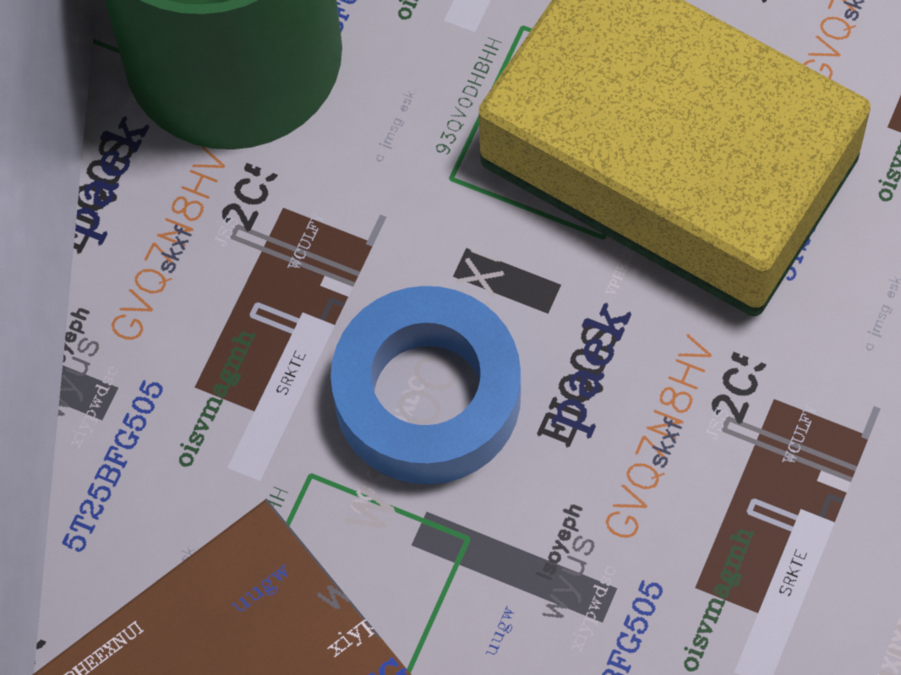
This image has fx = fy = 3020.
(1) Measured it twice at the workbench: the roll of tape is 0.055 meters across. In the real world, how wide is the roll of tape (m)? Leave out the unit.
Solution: 0.055
